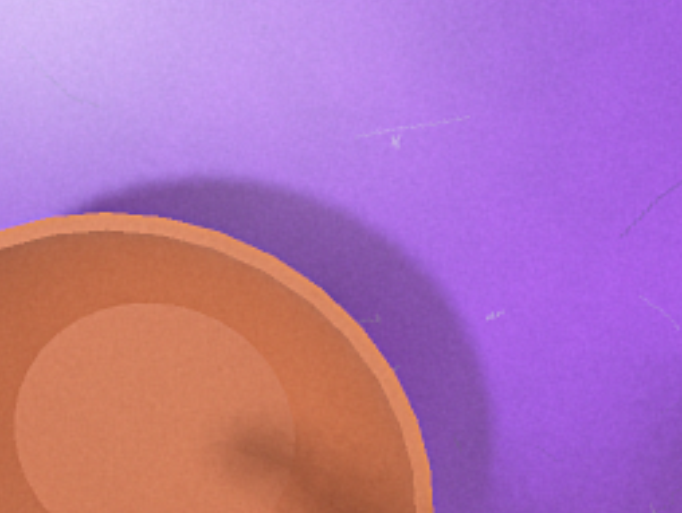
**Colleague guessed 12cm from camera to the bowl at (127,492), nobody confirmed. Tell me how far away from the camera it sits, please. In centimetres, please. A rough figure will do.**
24

